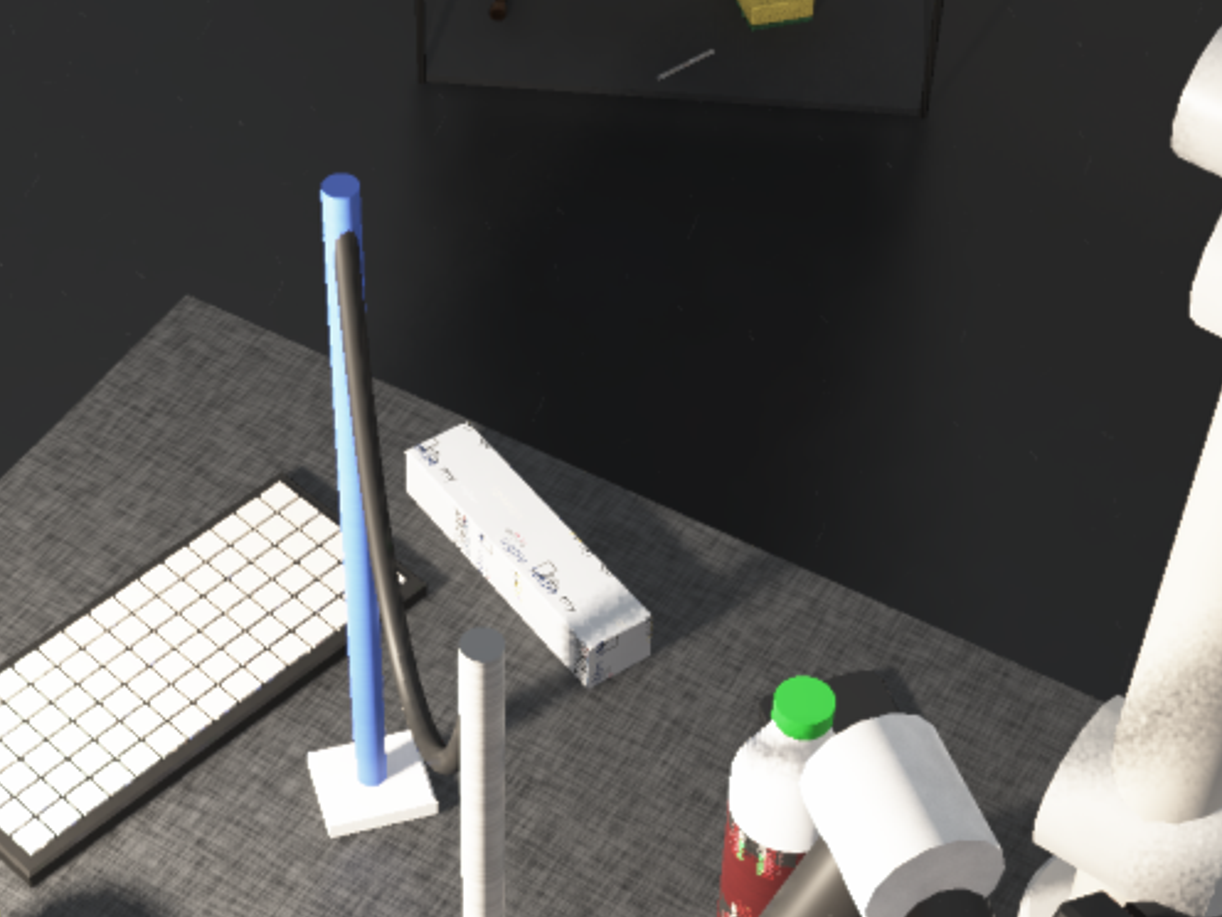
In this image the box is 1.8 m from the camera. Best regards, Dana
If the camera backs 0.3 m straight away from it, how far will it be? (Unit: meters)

2.1 m.

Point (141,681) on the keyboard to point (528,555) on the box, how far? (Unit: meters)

~0.25 m.

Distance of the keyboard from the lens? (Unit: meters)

~1.75 m.

